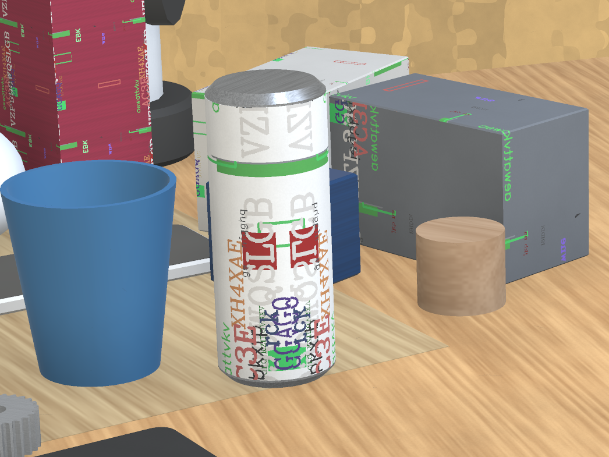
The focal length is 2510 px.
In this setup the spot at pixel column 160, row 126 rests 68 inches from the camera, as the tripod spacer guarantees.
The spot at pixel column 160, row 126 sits 68 inches from the camera.
